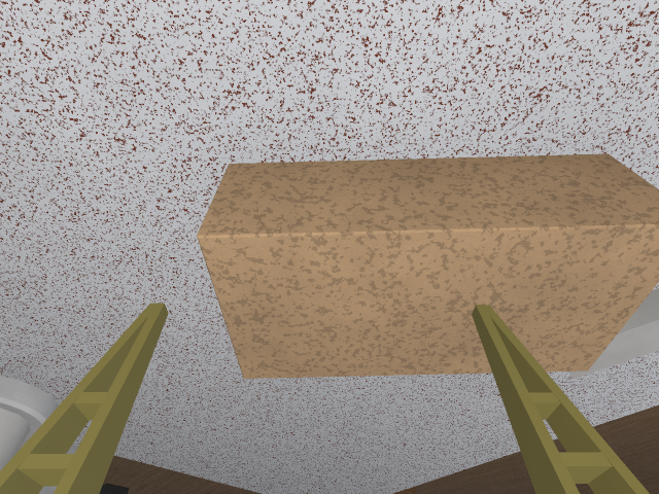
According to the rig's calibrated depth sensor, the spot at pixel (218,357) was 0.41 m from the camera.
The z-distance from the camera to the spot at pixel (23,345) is 0.39 m.
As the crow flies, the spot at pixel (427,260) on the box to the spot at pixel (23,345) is 0.45 m.
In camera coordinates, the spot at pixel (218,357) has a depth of 0.41 m.
